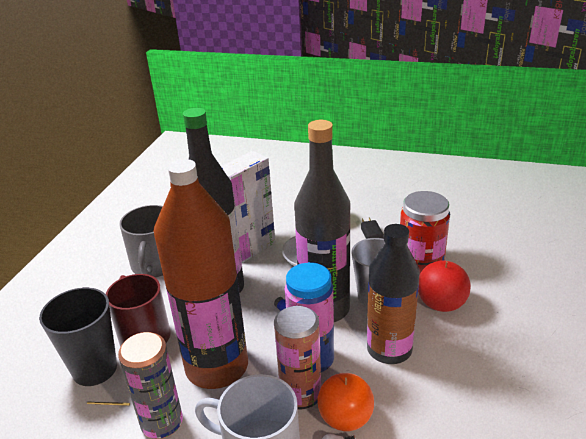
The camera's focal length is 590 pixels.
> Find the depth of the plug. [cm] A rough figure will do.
Along the camera's viewing axis, the plug is 103cm out.
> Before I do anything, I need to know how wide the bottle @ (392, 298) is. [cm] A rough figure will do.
The width of the bottle @ (392, 298) is 6cm.
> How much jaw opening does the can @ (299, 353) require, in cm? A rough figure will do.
Measured across, the can @ (299, 353) comes to 5cm.
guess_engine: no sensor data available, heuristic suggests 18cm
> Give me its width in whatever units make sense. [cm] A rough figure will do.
For the can @ (299, 353), the width is 5cm.
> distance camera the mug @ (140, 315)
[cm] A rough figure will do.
The camera sees the mug @ (140, 315) at a depth of 80cm.
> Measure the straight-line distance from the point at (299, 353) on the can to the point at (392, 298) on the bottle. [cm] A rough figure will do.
The segment joining the point at (299, 353) on the can and the point at (392, 298) on the bottle has a length of 14cm.
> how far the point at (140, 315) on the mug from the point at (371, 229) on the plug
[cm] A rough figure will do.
The direct distance between the point at (140, 315) on the mug and the point at (371, 229) on the plug works out to 43cm.
